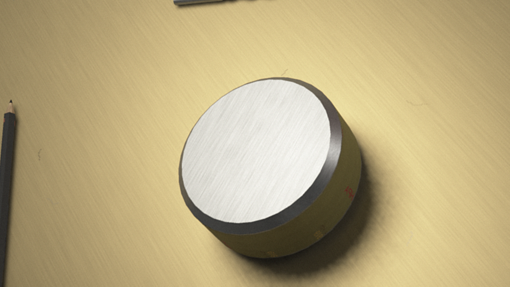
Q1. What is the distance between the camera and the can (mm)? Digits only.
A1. 539

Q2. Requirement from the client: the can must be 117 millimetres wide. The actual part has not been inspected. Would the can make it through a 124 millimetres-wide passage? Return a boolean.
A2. True

